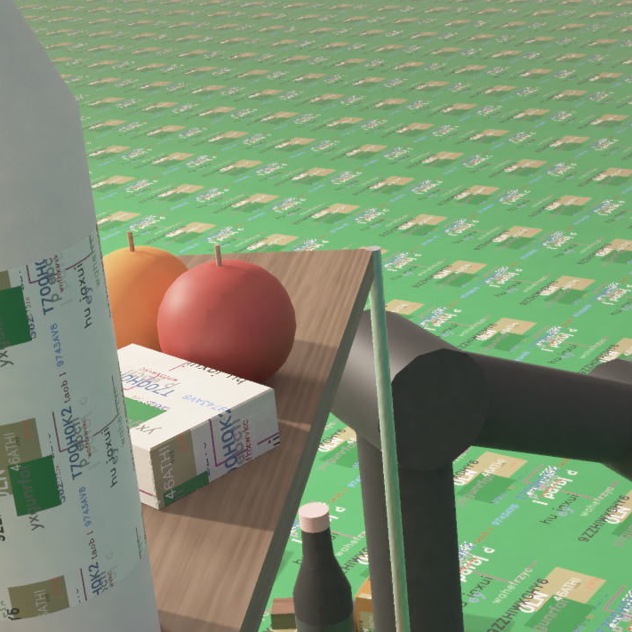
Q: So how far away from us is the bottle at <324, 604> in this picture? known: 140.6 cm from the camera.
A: 140.6 cm
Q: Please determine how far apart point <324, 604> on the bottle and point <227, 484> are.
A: 85 cm
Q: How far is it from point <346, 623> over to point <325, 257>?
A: 67.6 cm
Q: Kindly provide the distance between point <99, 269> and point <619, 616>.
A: 127.3 cm
